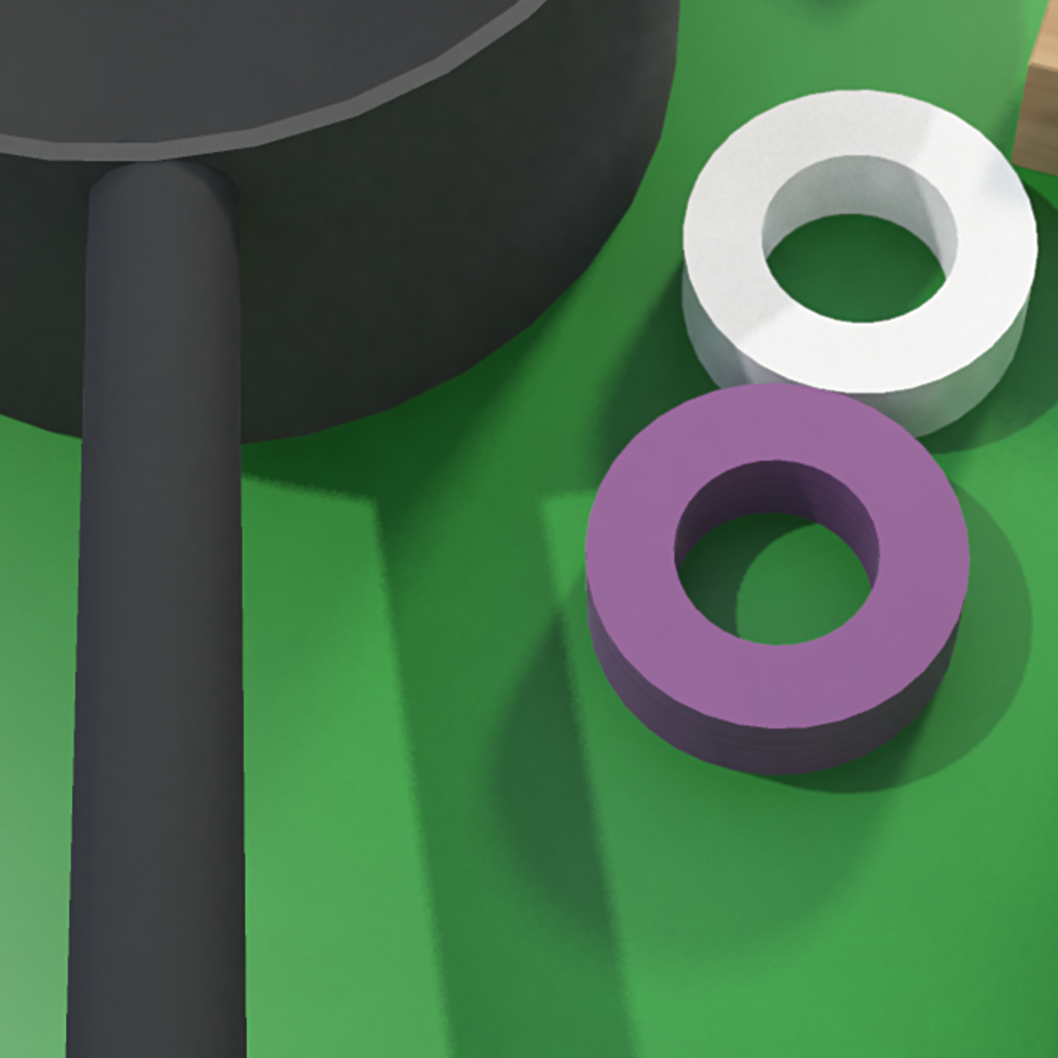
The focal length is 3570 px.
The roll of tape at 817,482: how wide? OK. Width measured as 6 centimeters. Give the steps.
Real size = 6.0 cm, as given
So the width is 6.0 cm.
